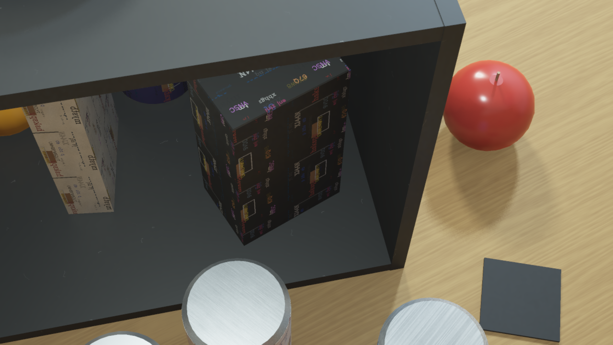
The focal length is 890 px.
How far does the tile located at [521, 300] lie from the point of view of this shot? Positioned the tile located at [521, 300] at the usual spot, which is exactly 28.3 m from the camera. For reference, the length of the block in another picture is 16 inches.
28.3 m can't be right. It looks like about 28.3 inches.
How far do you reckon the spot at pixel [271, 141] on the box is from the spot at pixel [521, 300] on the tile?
10 inches.
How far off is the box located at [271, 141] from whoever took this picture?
24.6 inches.
